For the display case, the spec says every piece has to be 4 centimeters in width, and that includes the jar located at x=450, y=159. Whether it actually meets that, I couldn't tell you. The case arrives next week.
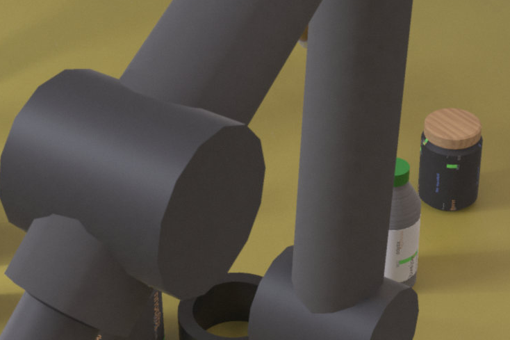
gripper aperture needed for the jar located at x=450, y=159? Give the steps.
Depth: about 139.5 cm
Edge pixels: (420, 157), (480, 162)
Span in the image = sqrt((480 - 420)^2 + (162 - 157)^2) = 60 px
Focal length: about 1350 px
True span = depth * span in the image / focal length = 139.5 * 60 / 1350 = 6.2 cm
